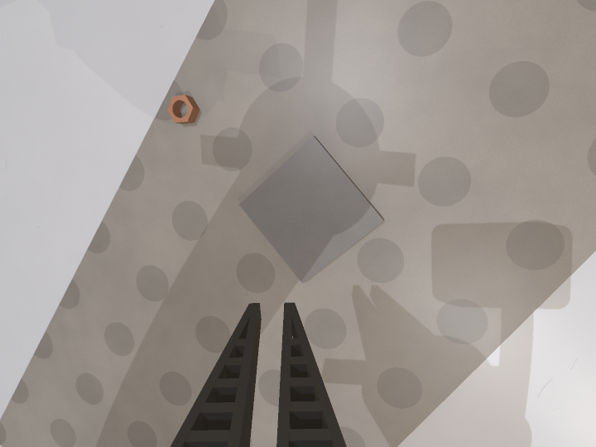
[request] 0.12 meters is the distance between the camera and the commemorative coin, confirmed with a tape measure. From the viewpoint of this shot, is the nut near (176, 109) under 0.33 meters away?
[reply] yes
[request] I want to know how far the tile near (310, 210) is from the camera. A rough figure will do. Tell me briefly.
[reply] Close to 0.23 meters.
